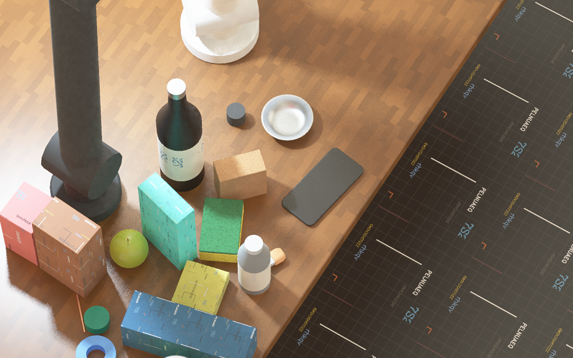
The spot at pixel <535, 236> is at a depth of 5.09 metres.
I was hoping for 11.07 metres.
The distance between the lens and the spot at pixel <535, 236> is 5.09 metres.
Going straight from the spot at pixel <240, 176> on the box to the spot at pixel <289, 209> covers 0.12 metres.
